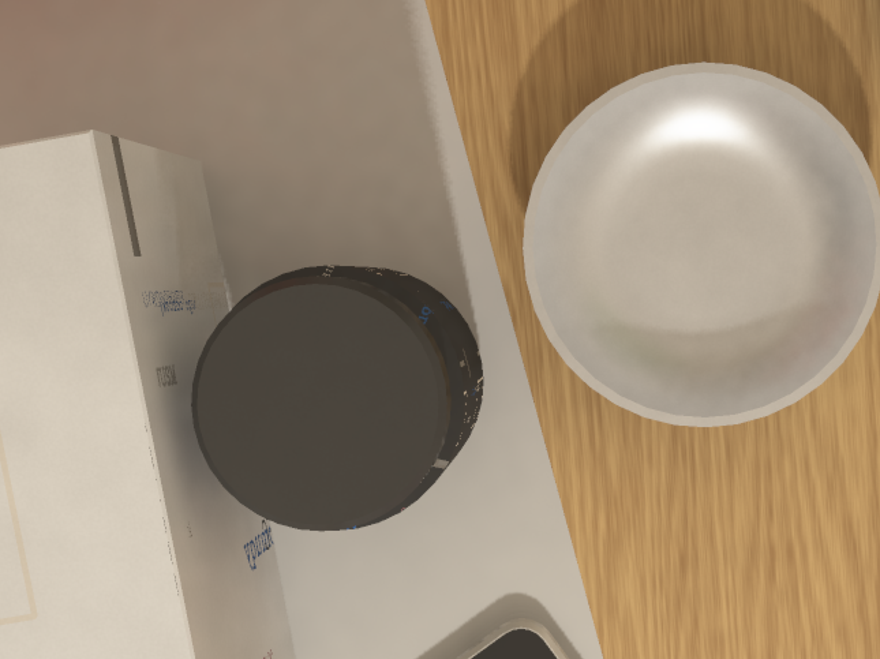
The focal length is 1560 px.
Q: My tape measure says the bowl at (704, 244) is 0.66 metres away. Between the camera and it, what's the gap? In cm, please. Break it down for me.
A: Distance from the camera = 66.0 cm (given)
So the depth is 66.0 cm.
